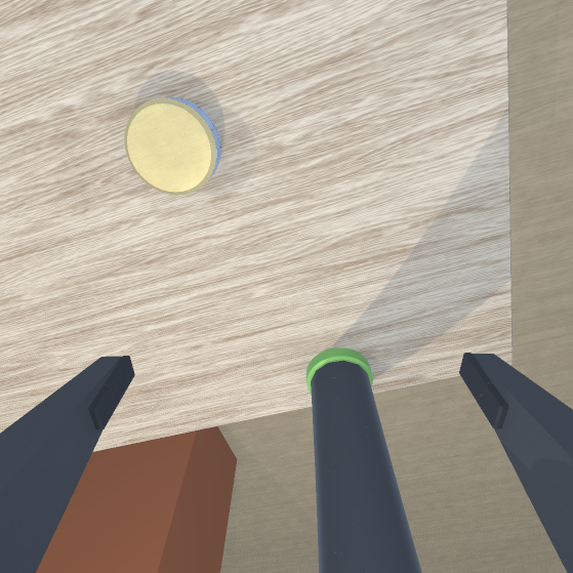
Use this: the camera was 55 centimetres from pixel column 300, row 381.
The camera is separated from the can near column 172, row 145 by 35 centimetres.
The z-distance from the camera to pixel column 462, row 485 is 217 centimetres.
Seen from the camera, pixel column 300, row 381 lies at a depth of 55 centimetres.
